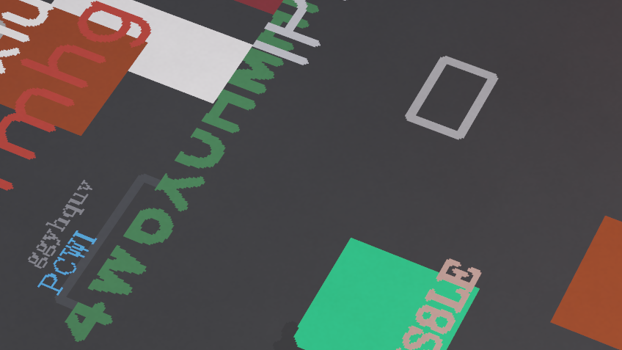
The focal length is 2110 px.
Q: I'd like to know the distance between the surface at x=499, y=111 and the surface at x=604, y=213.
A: 0.029 meters
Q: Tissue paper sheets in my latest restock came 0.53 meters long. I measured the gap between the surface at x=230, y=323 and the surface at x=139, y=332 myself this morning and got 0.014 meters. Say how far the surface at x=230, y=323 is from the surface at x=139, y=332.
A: 0.014 meters
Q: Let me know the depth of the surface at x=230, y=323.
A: 0.325 meters
